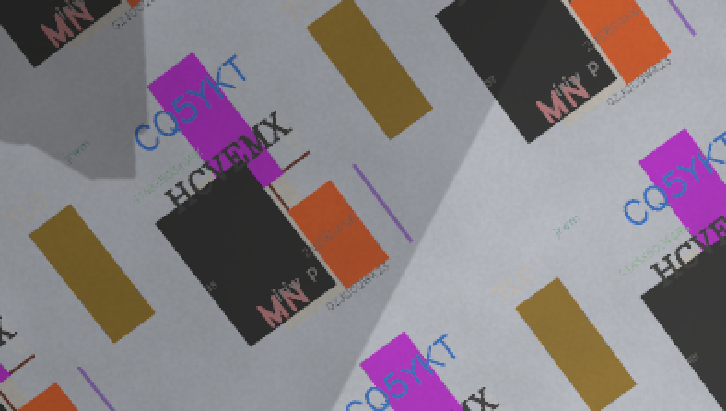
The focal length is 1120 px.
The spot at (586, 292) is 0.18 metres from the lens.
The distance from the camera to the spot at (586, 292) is 0.18 metres.
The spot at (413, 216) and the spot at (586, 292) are 0.03 metres apart.
